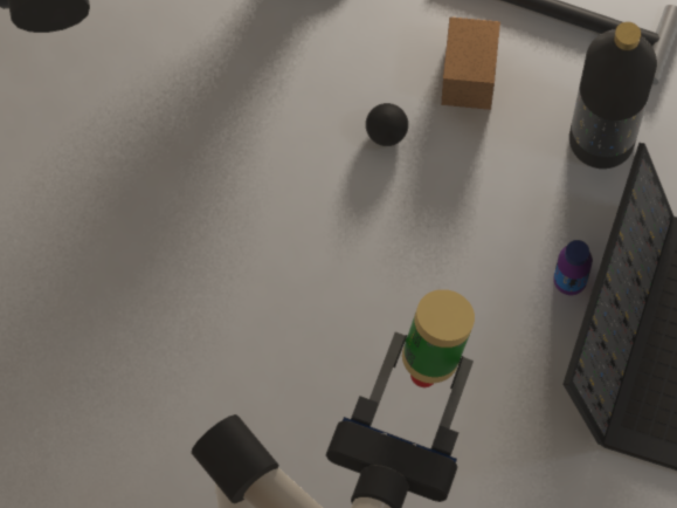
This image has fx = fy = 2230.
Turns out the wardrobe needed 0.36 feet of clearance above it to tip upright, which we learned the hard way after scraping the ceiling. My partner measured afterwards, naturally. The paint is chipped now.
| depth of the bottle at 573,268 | 9 feet |
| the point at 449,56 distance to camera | 9 feet |
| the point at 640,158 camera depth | 9 feet |
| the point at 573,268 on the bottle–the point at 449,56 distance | 1 foot |
